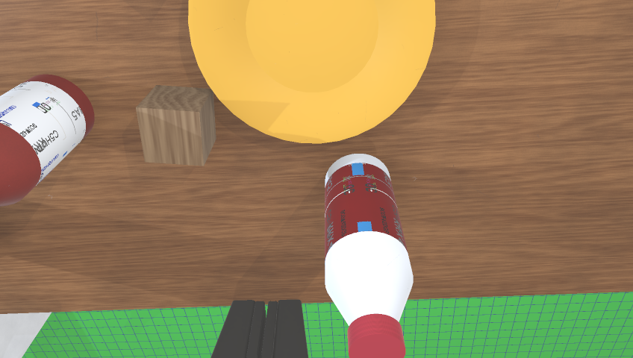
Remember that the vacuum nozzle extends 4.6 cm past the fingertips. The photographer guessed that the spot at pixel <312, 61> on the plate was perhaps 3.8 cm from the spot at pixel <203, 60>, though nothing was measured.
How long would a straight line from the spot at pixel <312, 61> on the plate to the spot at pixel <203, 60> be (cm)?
About 7.5 cm.
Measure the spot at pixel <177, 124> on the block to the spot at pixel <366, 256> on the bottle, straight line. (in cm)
About 15.4 cm.
